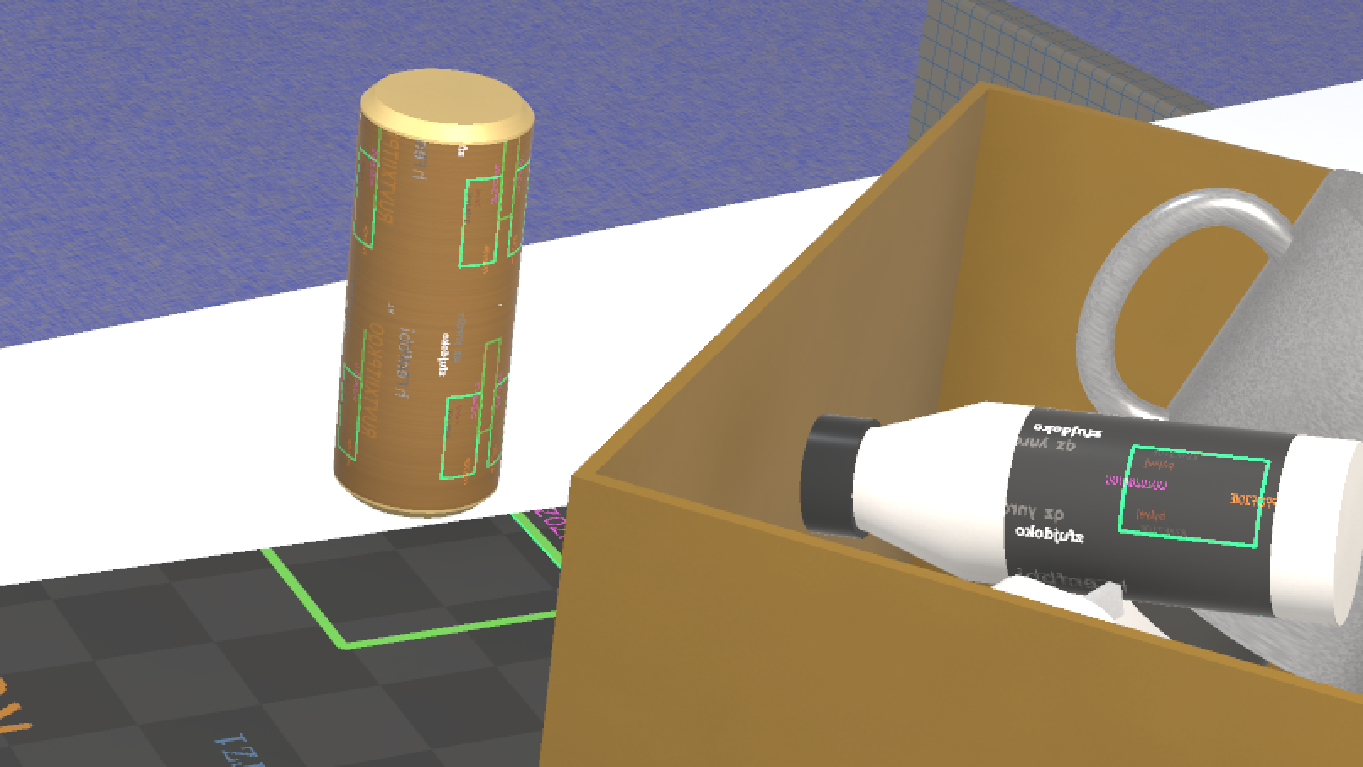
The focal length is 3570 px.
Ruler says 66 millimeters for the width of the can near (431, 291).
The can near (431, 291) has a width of 66 millimeters.
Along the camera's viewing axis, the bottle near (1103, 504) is 1068 millimeters out.
